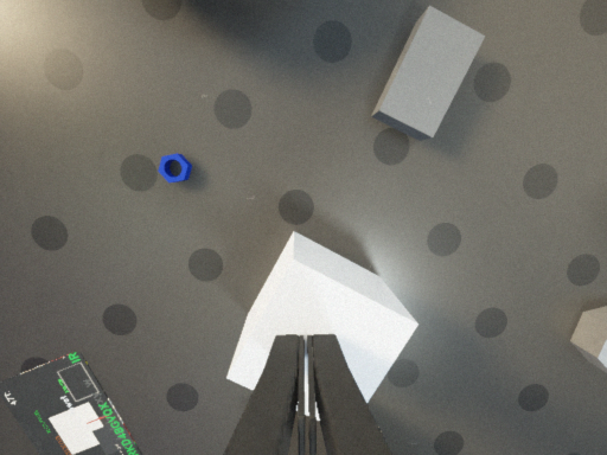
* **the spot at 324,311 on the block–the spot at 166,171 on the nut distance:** 102 millimetres.
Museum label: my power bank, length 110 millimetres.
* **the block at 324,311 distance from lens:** 115 millimetres.
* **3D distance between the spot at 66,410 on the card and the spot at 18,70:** 183 millimetres.
